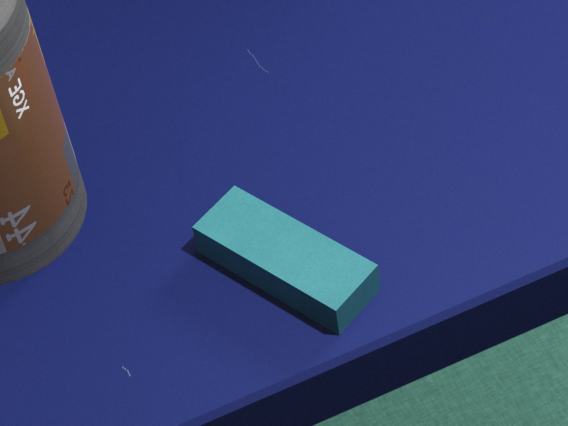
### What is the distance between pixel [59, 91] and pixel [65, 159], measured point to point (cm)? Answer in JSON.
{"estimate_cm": 7}

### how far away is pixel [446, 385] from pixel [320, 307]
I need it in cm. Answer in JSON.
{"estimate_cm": 100.8}

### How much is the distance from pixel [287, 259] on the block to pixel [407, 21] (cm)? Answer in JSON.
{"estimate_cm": 12.7}

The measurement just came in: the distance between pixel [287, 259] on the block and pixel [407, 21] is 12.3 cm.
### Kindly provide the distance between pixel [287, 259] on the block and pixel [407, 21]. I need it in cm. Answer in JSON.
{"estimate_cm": 12.3}

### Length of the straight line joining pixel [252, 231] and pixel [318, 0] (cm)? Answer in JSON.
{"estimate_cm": 12}

